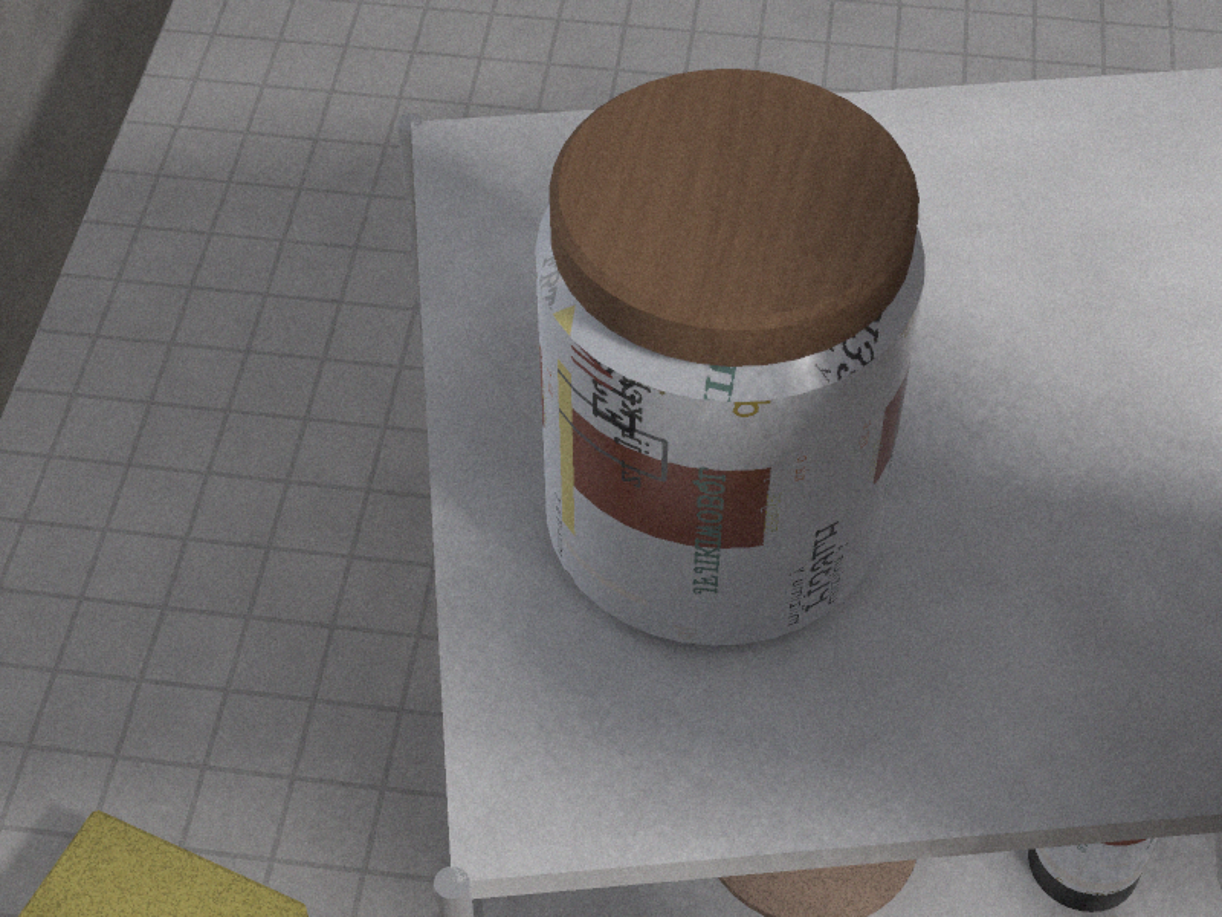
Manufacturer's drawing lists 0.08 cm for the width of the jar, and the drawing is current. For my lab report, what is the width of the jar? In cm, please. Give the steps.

0.08 cm can't be right, so I'll go by the picture.
Depth ≈ 44.6 cm
Opposite edges: (539, 356), (911, 356)
Size in pixels = 911 − 539 = 372 px
Focal length ≈ 2040 px
Physical size = depth × size in pixels / focal length = 44.6 × 372 / 2040 = 8.1 cm
